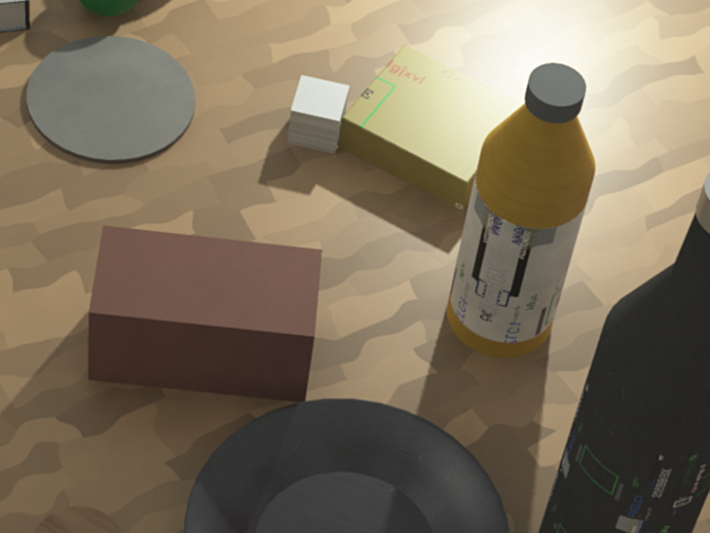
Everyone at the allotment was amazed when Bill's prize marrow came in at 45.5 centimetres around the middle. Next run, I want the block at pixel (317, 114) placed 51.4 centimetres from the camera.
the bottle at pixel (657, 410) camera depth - 102.5 centimetres.
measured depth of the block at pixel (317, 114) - 132.5 centimetres.
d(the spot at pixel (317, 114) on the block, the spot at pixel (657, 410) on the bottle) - 37.5 centimetres.
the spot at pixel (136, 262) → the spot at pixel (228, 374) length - 7.8 centimetres.
